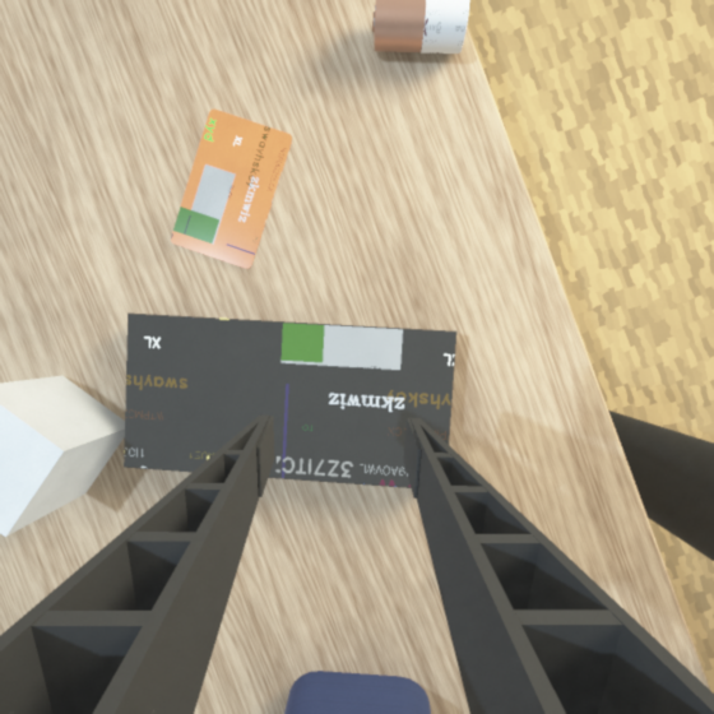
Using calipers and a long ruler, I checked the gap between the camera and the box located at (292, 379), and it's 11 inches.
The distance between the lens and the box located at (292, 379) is 11 inches.
